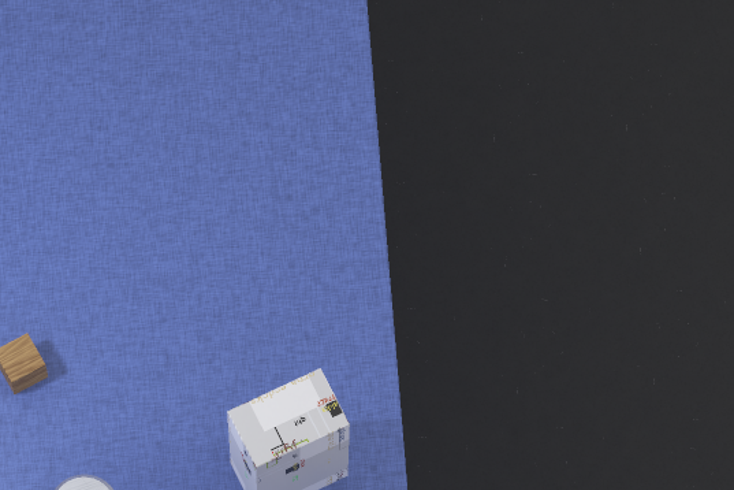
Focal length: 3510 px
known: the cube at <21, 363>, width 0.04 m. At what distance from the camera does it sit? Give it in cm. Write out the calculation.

Actual size = 4.0 cm (given)
Endpoints: (2, 373), (38, 354)
Size in pixels = sqrt((38 - 2)^2 + (373 - 354)^2) = 41 px
Depth = focal length * actual size / size in pixels = 3510 * 4.0 / 41 = 342.4 cm
